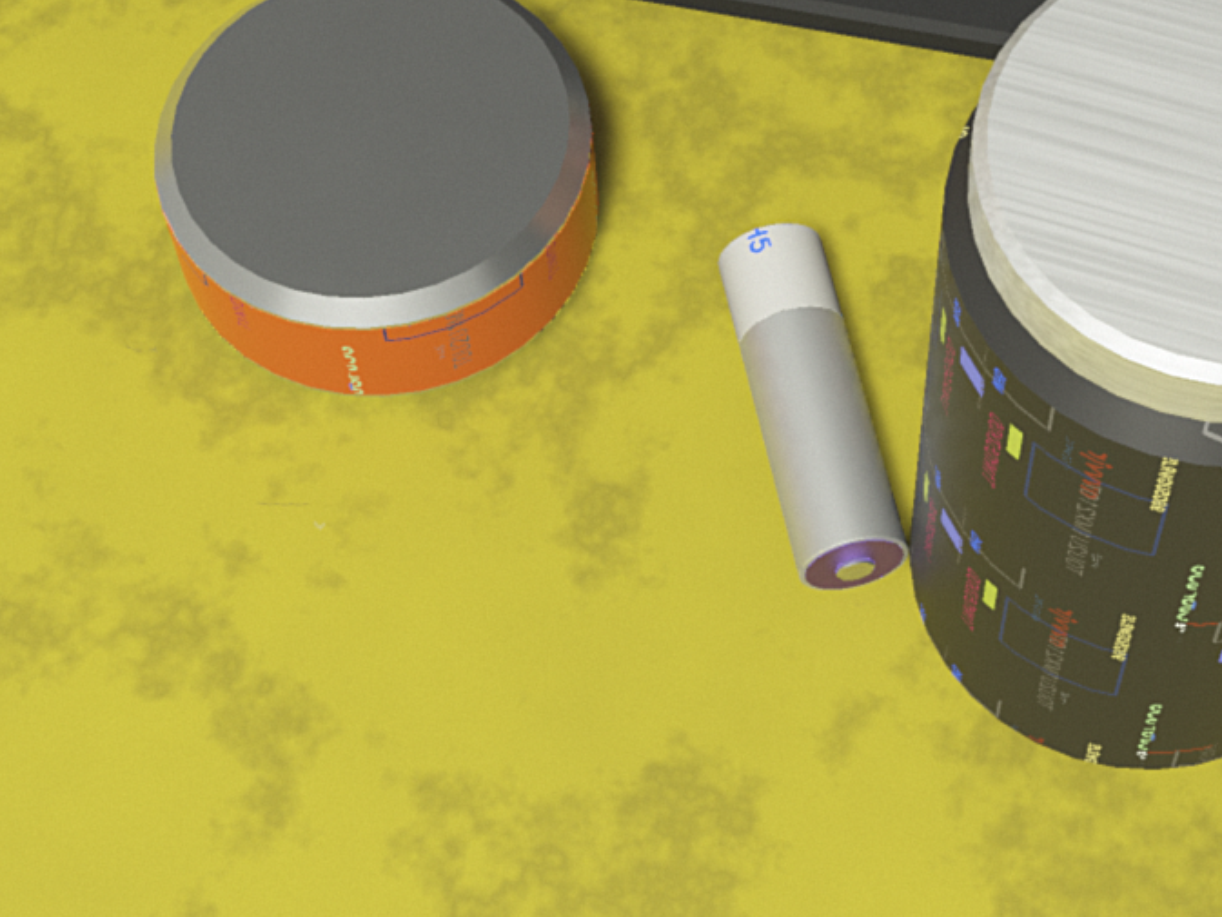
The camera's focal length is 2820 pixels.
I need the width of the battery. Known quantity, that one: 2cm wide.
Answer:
2cm, as you mentioned.
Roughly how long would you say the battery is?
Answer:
It's 7.2cm long.
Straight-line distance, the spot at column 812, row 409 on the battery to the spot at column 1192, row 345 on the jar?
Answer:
14.3cm
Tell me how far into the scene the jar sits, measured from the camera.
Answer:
The camera is 38.8cm from the jar.
